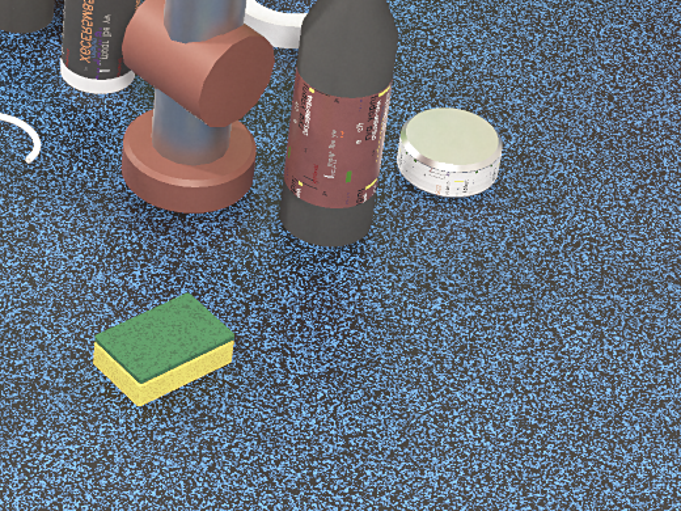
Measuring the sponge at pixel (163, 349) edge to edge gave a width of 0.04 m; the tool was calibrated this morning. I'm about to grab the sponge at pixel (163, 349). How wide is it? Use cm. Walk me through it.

Real size: about 4.0 cm (given)
So the width is 4.0 cm.
